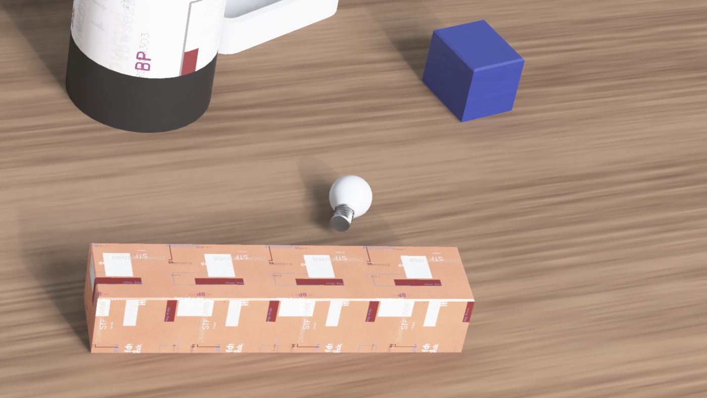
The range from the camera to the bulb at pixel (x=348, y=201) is 1.244 meters.
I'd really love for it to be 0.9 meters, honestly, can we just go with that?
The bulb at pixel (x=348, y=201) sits 1.244 meters from the camera.
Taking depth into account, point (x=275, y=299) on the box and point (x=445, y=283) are 0.095 meters apart.
